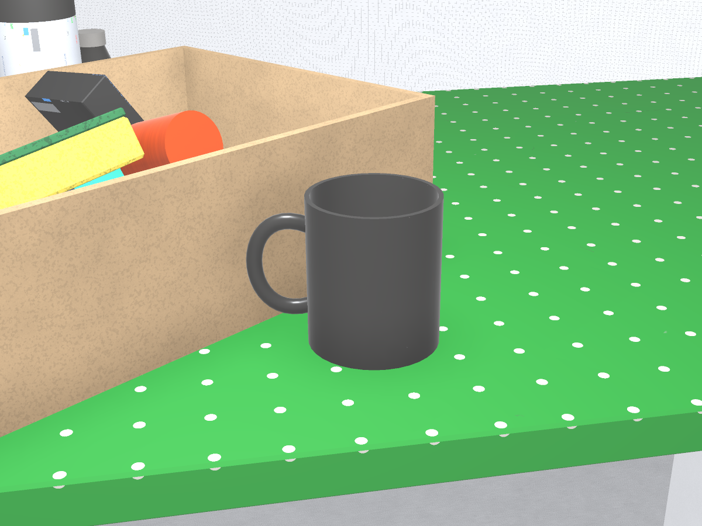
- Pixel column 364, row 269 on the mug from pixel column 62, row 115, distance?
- Approx. 32 centimetres.
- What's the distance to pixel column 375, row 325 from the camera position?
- Approx. 54.8 centimetres.
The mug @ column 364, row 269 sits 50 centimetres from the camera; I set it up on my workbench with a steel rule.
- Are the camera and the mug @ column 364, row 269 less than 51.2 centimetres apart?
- Yes.
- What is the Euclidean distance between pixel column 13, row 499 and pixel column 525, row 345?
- Approx. 28.8 centimetres.
